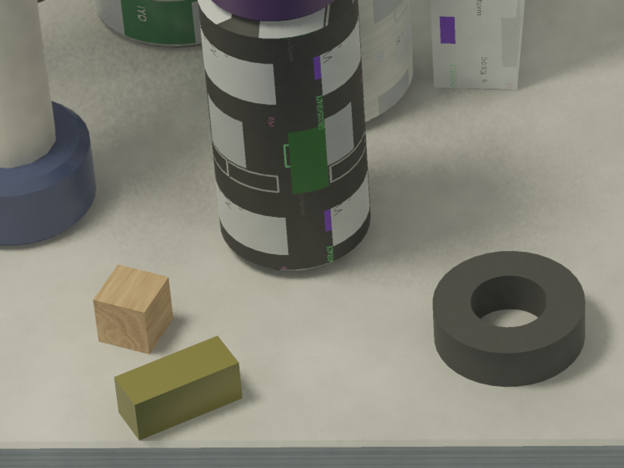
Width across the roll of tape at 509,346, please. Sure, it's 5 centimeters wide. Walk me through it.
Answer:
Real size ≈ 5.0 cm (from the question)
There's nothing to calculate: the width is 5.0 cm.
